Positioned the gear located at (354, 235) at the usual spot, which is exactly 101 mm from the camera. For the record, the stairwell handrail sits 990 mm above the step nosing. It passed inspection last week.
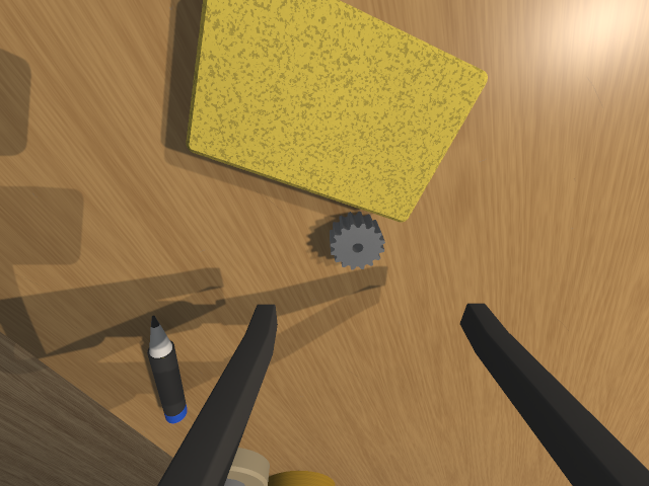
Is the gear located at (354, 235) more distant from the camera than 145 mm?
no
